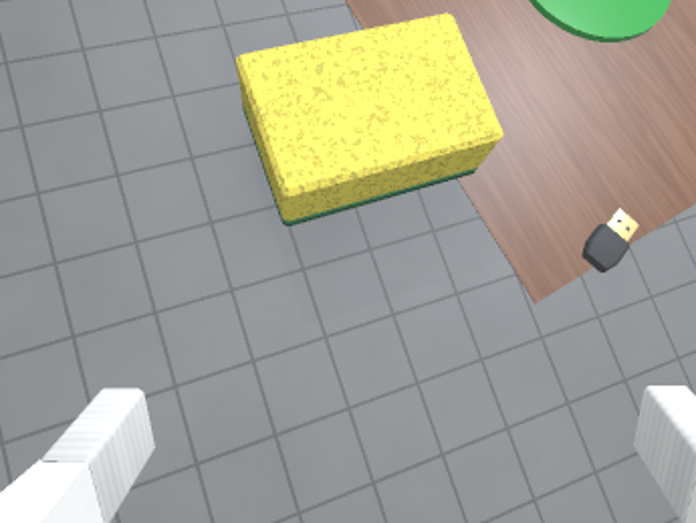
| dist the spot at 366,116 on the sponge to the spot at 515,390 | 12.6 cm |
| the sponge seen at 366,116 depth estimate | 20.6 cm |
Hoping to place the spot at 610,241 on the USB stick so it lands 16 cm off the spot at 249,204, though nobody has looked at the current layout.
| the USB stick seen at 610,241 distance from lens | 23.5 cm |
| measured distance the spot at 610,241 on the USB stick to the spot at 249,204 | 15.8 cm |
